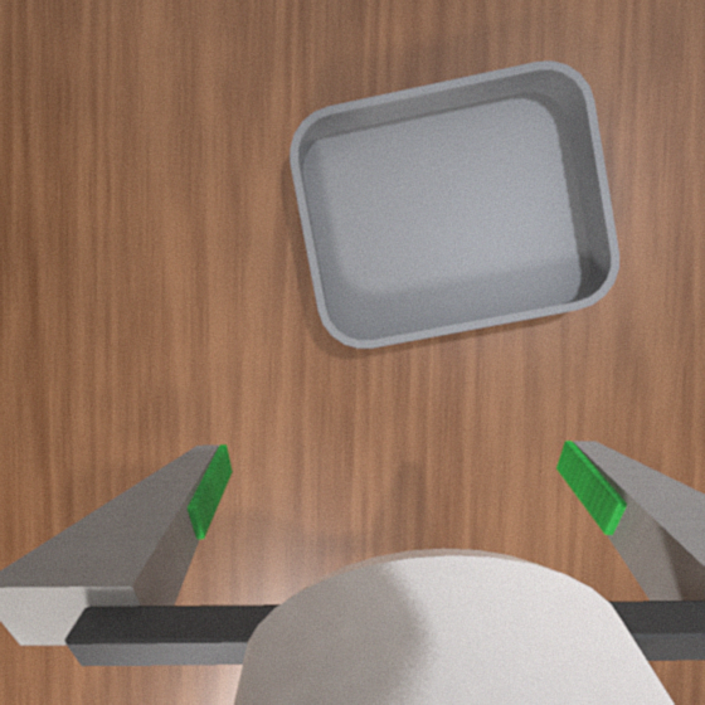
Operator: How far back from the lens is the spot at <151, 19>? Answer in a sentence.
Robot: The depth is 185mm.
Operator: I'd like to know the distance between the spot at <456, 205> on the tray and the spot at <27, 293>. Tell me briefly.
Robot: Approximately 246mm.
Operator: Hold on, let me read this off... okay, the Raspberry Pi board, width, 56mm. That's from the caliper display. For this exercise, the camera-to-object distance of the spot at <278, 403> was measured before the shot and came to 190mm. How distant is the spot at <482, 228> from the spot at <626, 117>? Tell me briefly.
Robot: 95mm
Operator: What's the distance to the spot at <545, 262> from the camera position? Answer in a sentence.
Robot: The depth is 180mm.
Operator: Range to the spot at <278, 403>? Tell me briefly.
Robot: Depth: 190mm.
